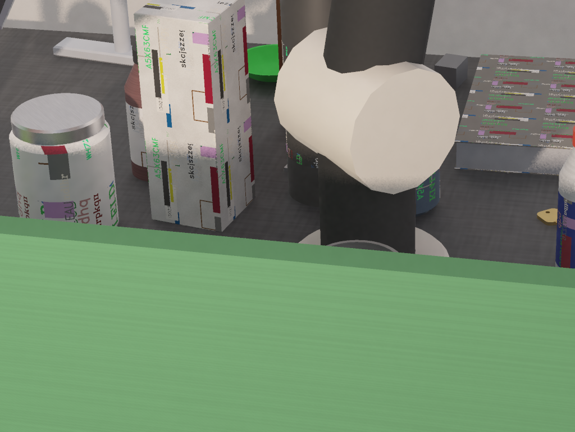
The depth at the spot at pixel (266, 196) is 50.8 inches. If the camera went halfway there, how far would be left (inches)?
25.4 inches
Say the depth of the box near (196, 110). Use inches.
47.3 inches
